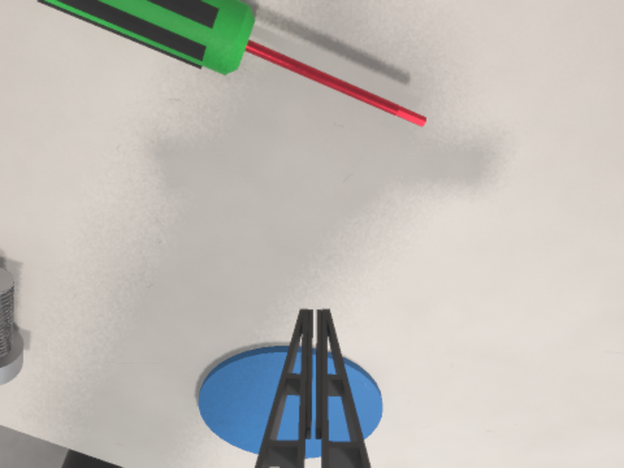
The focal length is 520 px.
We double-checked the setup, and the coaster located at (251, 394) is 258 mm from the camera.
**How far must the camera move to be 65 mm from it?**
193 mm

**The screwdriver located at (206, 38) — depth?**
about 134 mm

